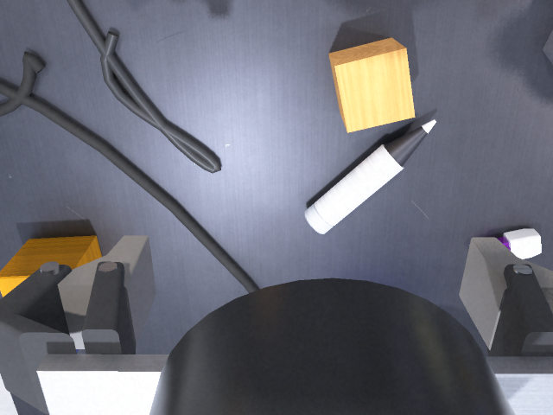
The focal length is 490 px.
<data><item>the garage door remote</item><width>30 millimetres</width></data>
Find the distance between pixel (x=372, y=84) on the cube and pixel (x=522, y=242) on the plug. It comes to 146 millimetres.
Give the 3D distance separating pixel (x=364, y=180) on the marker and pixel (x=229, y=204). approx 84 millimetres
